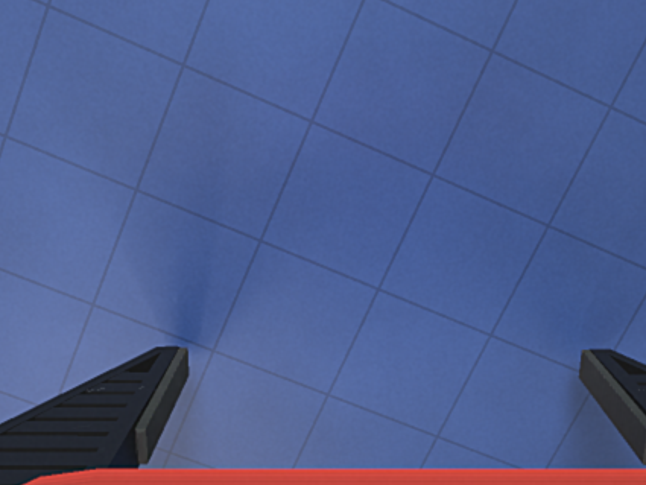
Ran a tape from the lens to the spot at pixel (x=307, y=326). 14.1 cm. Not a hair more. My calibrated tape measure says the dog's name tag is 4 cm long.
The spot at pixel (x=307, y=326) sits 14.1 cm from the camera.
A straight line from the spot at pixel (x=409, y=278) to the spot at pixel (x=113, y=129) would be 7 cm long.
